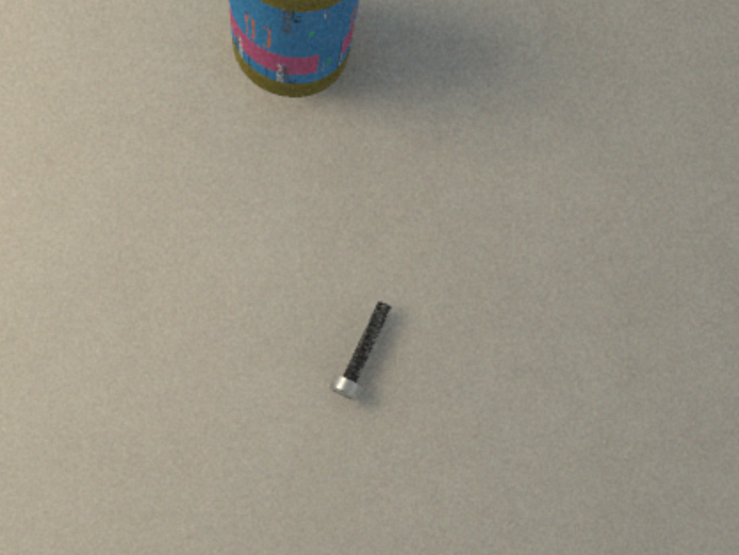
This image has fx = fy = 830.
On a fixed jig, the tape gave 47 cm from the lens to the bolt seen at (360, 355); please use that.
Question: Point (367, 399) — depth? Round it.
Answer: The depth is 48 cm.

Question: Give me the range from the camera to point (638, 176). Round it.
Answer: It's 54 cm away.

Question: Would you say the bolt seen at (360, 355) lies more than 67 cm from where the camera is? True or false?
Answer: false

